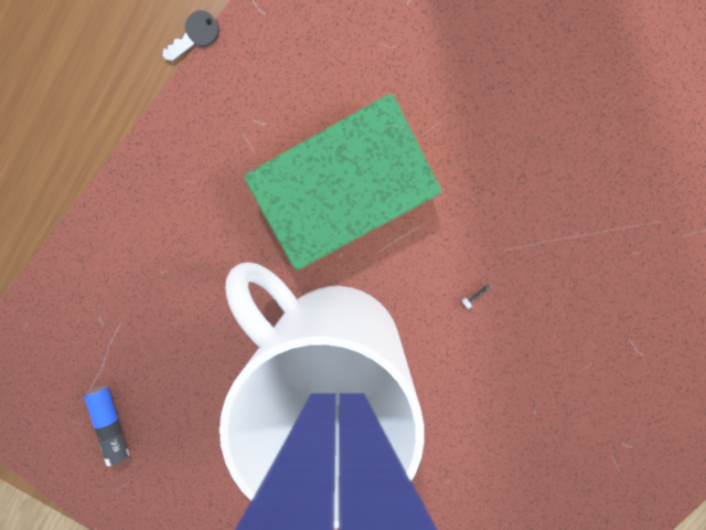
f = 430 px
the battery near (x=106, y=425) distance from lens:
282 millimetres.
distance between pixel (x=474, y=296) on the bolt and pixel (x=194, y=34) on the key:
233 millimetres.
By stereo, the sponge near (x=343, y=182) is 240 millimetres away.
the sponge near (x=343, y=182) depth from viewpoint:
240 millimetres.
